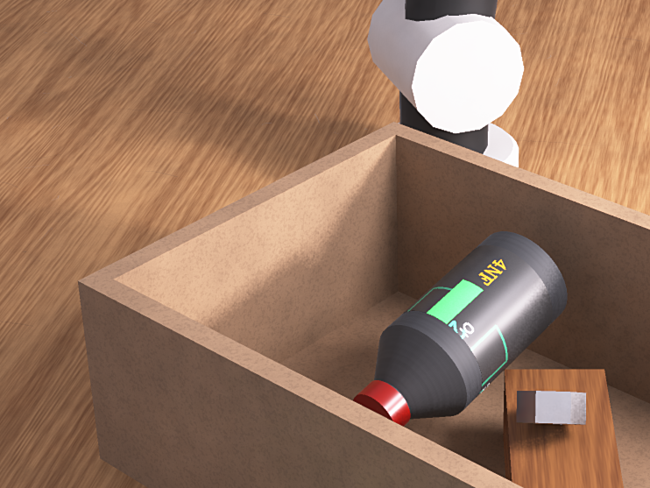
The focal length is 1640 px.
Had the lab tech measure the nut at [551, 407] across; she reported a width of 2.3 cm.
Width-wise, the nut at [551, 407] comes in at 2.3 cm.
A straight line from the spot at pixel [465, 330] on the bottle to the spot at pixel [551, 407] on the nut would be 9.7 cm long.
